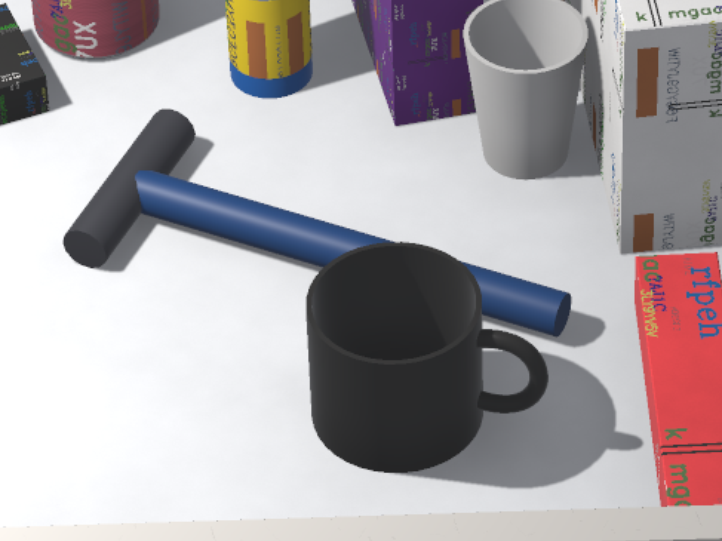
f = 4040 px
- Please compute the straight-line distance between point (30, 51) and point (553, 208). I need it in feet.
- 1 ft
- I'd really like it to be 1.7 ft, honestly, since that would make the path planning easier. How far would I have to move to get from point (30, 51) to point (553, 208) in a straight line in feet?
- 1 ft
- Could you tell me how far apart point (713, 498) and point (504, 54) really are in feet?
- 1.1 ft
